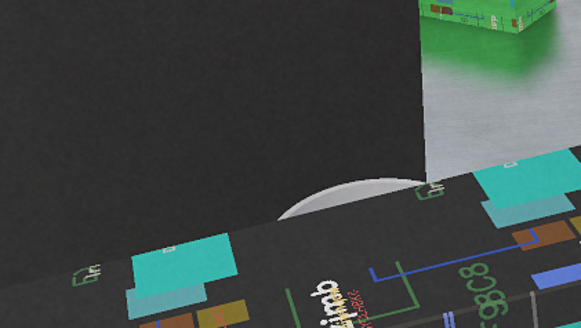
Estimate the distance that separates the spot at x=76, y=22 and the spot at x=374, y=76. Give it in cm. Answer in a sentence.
A straight line from the spot at x=76, y=22 to the spot at x=374, y=76 would be 14.1 cm long.
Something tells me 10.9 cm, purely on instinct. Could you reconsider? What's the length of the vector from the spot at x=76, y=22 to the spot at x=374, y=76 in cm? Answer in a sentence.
Measured in 3D, the distance from the spot at x=76, y=22 to the spot at x=374, y=76 is 14.1 cm.
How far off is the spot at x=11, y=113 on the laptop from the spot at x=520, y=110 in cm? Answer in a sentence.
The Euclidean distance from the spot at x=11, y=113 on the laptop to the spot at x=520, y=110 measures 31.7 cm.
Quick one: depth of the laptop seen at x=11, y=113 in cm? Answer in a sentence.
The laptop seen at x=11, y=113 has a depth from the camera of 48 cm.
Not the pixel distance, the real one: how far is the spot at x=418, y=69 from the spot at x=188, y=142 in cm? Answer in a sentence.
As the crow flies, the spot at x=418, y=69 to the spot at x=188, y=142 is 10.9 cm.
